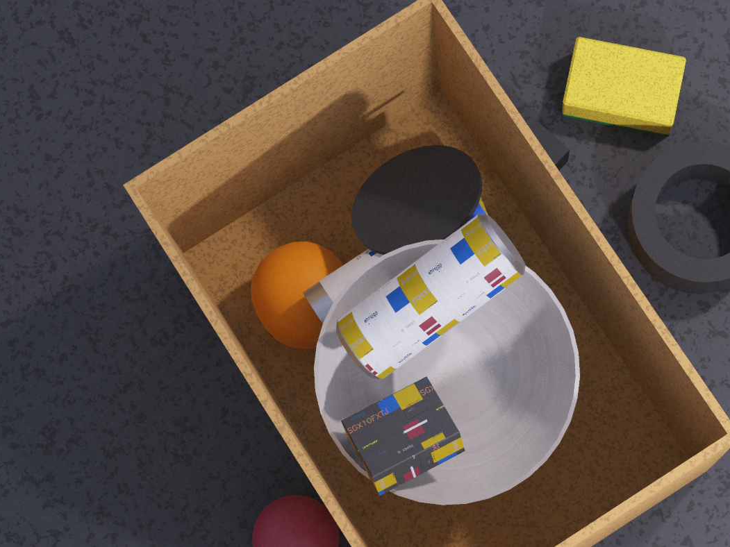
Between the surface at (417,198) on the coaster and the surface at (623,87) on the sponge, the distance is 0.7 feet.
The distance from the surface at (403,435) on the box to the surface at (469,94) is 0.9 feet.
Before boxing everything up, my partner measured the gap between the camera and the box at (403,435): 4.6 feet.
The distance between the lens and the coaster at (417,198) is 4.9 feet.
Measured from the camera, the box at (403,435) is 4.6 feet away.
